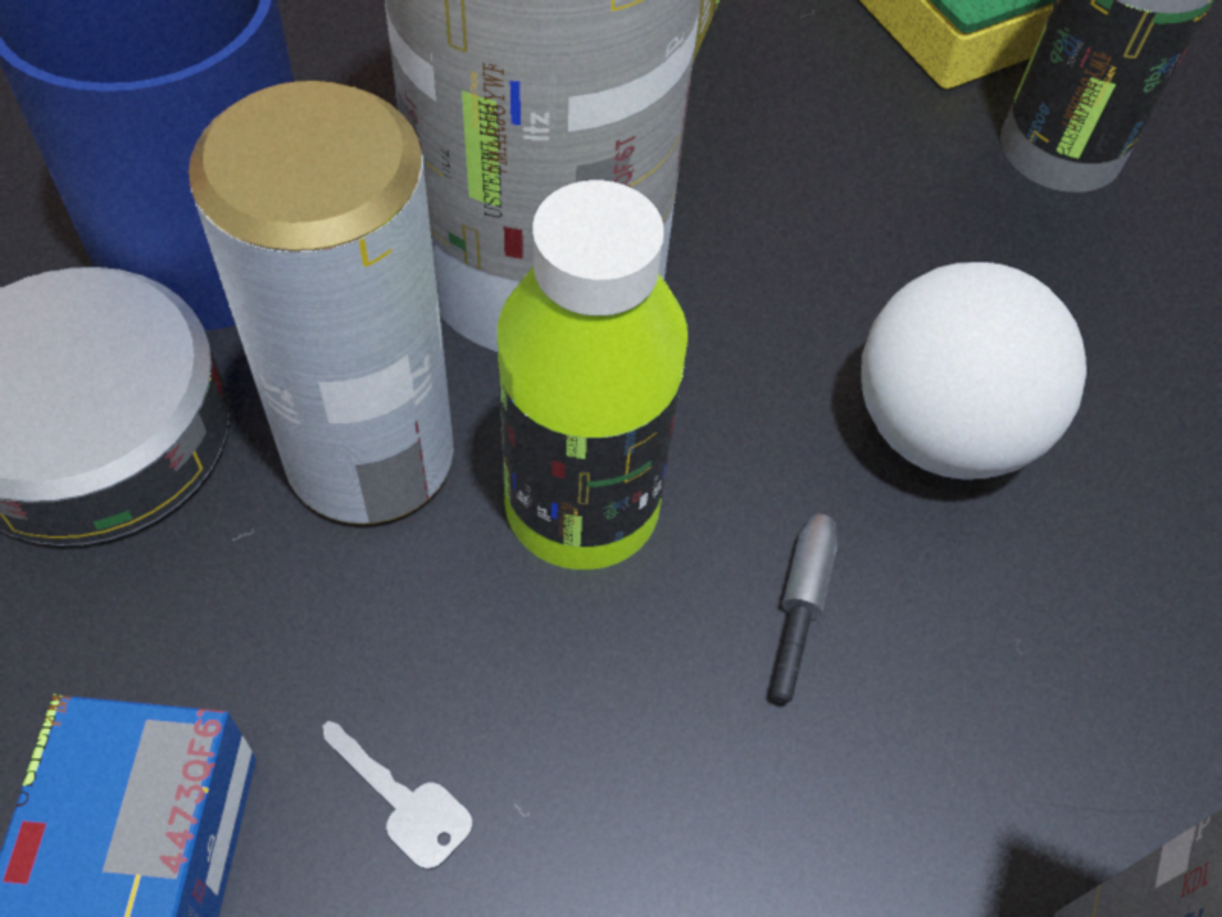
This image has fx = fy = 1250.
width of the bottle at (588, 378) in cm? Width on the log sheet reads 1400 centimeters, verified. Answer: I think there's been a mix-up: it looks like 4.6 centimeters, not 1400 centimeters.
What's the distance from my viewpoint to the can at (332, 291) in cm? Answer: About 29 centimeters.
